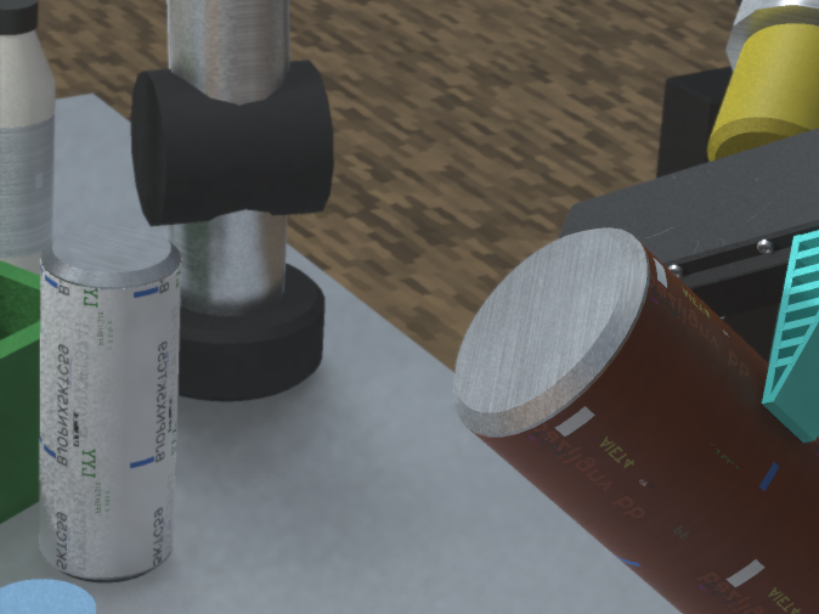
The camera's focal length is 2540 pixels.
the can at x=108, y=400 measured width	5.2cm
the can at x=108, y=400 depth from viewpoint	96.4cm
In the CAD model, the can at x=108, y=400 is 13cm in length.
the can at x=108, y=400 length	13cm
